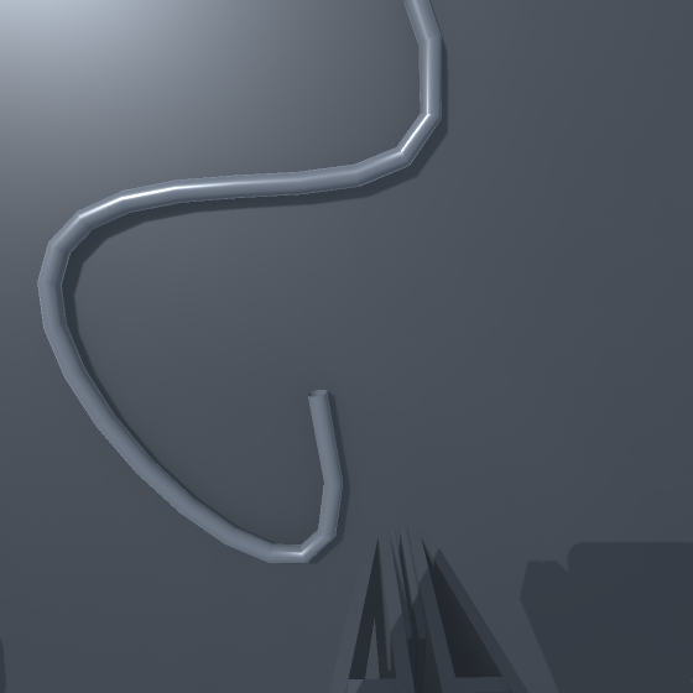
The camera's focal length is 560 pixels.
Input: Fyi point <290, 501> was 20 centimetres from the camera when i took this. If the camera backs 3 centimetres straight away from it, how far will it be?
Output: 23 centimetres.
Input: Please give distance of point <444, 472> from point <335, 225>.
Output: Roughly 9.4 centimetres.
